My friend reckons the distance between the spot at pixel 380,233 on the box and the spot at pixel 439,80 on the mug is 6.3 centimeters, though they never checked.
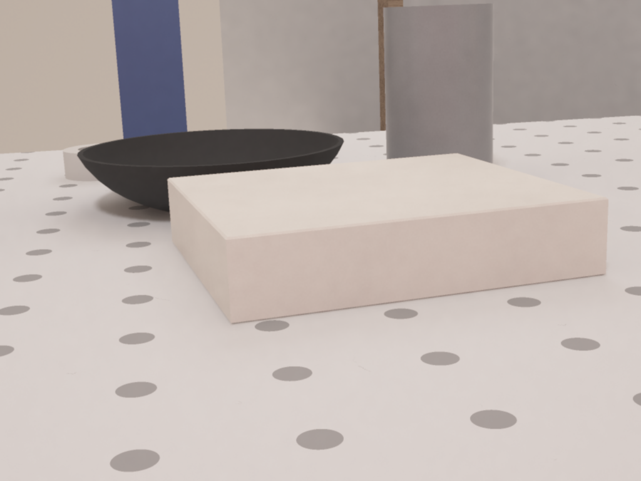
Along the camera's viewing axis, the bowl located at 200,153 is 61.3 centimeters out.
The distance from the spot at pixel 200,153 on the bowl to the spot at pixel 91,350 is 31.3 centimeters.
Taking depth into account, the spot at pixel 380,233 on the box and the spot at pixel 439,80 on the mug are 22.1 centimeters apart.
